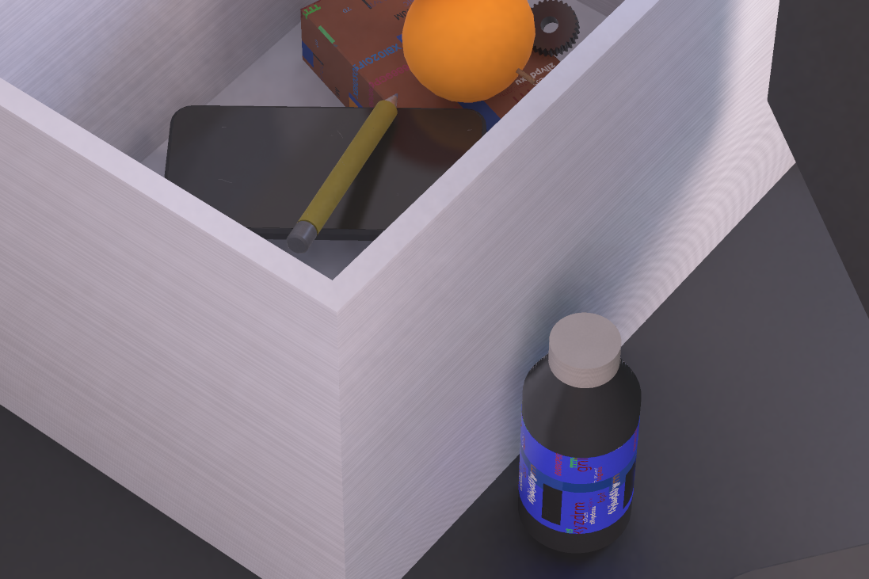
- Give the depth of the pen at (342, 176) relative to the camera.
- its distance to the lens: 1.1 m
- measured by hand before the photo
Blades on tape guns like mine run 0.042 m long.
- 1.1 m
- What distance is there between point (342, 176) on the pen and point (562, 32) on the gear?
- ~0.1 m
